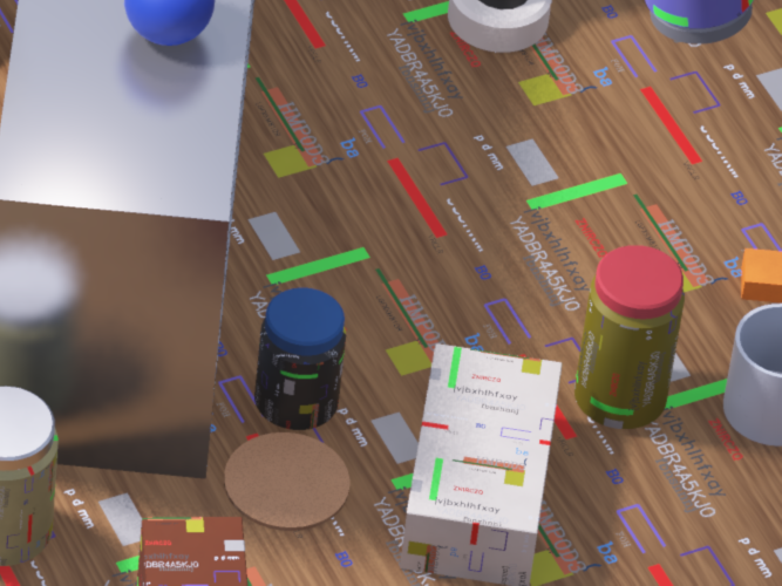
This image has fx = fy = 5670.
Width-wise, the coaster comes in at 9 cm.
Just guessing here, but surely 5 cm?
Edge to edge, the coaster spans 9 cm.
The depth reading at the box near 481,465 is 417 cm.
